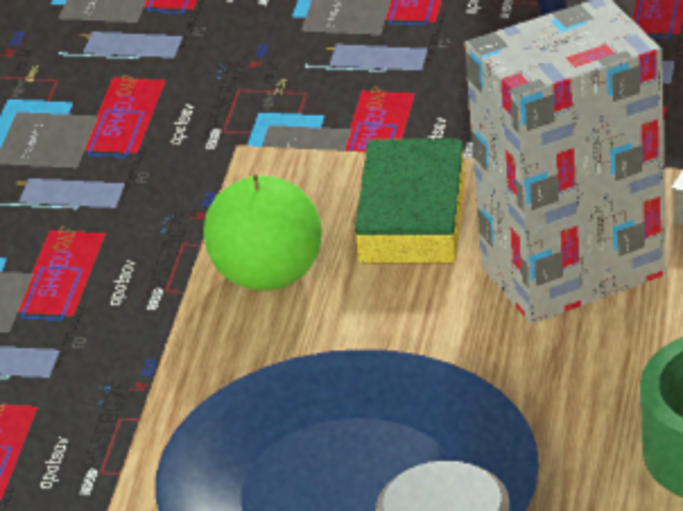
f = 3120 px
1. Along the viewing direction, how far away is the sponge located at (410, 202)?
~1.88 m.
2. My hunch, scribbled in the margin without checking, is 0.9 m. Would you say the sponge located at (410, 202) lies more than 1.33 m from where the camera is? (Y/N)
Y.
